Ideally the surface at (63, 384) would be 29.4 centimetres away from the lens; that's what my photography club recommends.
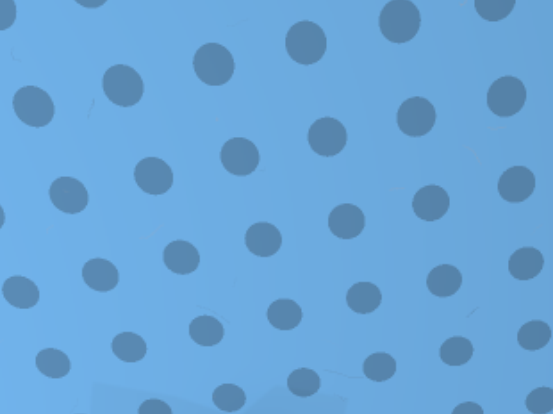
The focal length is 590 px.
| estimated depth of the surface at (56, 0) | 27 centimetres |
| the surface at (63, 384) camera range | 32.3 centimetres |
